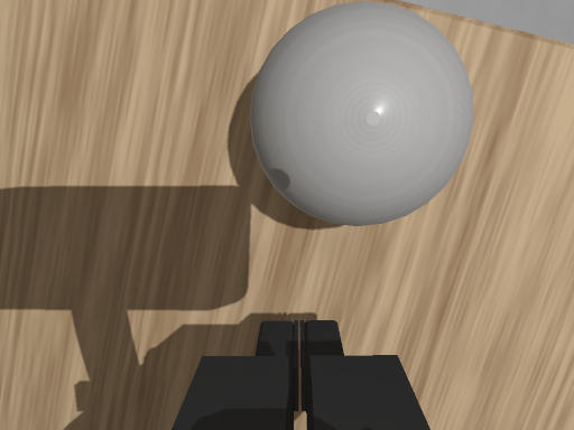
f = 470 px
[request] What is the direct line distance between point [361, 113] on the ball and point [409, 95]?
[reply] Around 1.1 centimetres
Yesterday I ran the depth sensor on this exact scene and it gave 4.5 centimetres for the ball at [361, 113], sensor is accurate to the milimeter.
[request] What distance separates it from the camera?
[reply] 4.5 centimetres
